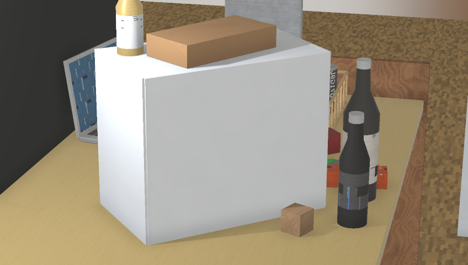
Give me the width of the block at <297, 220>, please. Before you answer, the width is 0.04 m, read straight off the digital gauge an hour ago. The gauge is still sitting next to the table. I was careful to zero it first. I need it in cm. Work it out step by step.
Real size ≈ 4.0 cm (your figure)
There's nothing to calculate: the width is 4.0 cm.
